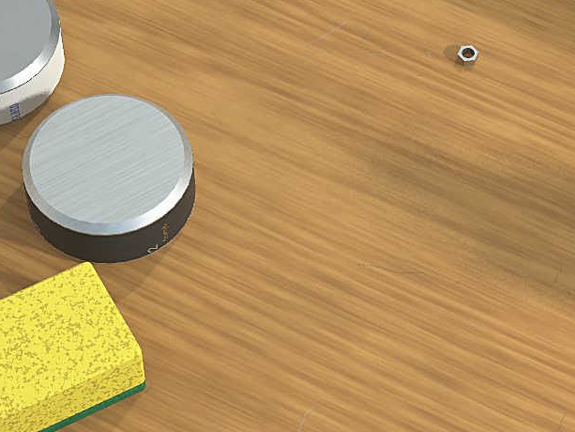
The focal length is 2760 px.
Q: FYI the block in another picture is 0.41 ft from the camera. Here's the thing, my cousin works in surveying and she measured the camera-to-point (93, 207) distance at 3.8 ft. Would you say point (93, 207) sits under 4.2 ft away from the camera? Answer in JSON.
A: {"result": true}
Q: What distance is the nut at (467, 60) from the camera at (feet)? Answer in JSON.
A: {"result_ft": 4}
